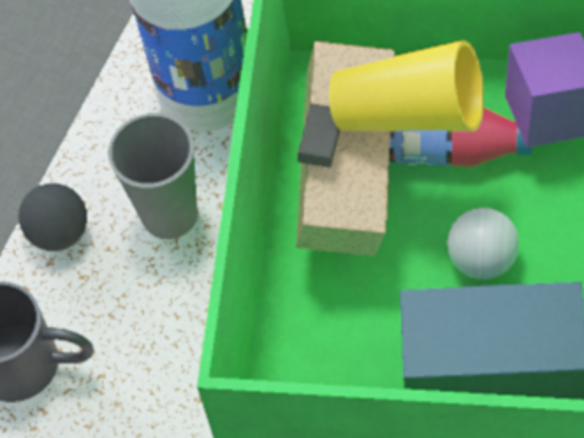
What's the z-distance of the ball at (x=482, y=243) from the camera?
5.3 ft
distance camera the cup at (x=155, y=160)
5.5 ft
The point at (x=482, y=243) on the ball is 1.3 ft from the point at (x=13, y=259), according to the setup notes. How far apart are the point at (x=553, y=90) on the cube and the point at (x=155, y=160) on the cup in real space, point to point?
1.1 ft
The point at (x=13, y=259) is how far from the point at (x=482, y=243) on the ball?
1.3 ft
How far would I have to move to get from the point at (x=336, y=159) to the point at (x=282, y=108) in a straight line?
0.5 ft
